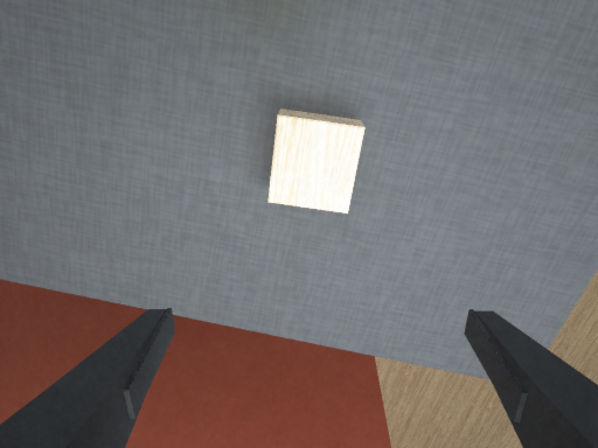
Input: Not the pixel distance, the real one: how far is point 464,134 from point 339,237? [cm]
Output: roughly 11.9 centimeters
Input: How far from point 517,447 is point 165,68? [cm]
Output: Close to 200.1 centimeters.
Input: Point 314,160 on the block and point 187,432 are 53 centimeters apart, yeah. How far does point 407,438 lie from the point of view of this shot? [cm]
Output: It's 161.1 centimeters away.
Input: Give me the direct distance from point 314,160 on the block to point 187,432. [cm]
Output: Using the given value, 53 centimeters.
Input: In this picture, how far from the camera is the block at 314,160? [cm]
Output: The depth is 25.8 centimeters.
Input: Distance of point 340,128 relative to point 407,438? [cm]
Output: 169.6 centimeters
